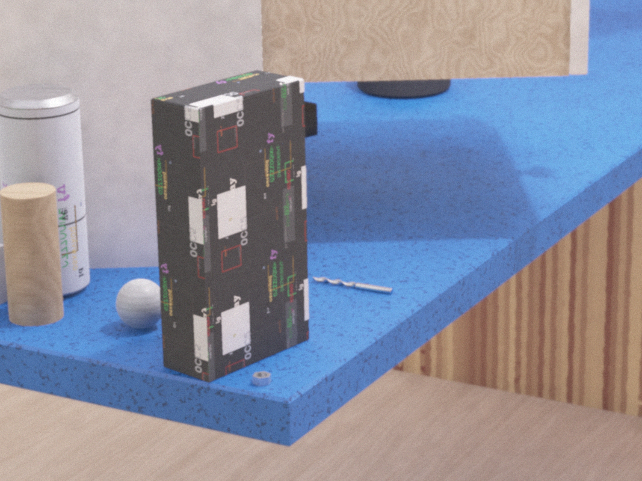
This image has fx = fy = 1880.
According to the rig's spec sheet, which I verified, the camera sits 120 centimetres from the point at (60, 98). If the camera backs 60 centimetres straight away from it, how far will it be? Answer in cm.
180 centimetres.
